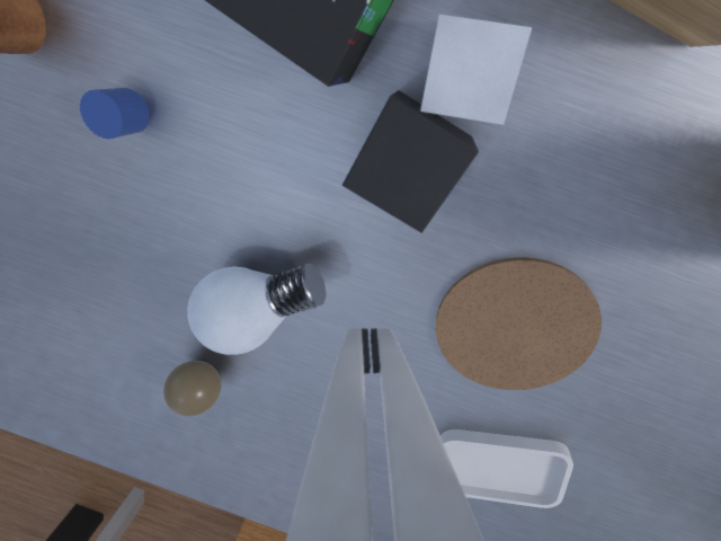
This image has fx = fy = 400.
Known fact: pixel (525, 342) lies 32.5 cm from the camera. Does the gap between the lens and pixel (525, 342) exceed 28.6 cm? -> yes
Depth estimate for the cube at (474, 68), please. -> 20.8 cm
